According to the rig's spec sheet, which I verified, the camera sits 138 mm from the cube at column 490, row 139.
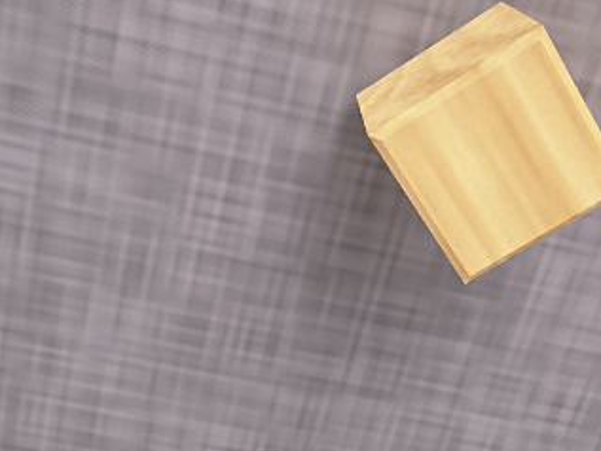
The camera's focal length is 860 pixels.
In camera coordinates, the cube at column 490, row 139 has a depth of 138 mm.
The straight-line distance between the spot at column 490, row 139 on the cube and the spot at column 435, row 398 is 76 mm.
